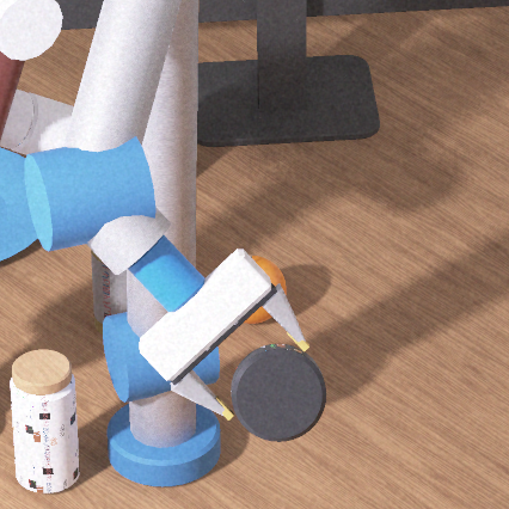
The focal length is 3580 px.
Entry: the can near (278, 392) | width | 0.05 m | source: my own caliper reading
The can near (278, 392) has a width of 0.05 m.
